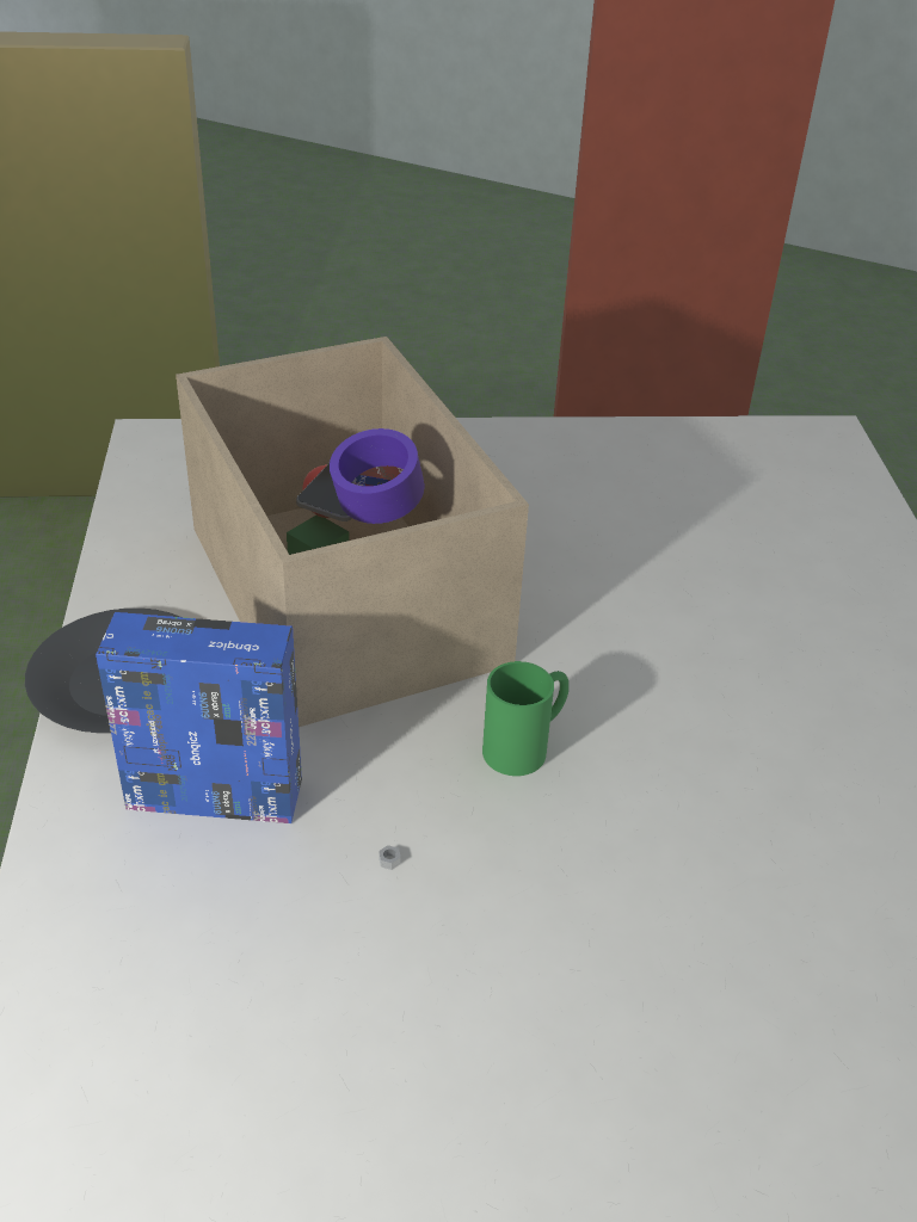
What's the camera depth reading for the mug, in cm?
In camera coordinates, the mug has a depth of 125.9 centimeters.

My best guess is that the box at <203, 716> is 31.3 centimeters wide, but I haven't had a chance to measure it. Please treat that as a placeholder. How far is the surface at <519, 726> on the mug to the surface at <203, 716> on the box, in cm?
The straight-line distance between the surface at <519, 726> on the mug and the surface at <203, 716> on the box is 30.8 centimeters.

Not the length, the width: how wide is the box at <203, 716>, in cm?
The box at <203, 716> has a width of 17.3 centimeters.

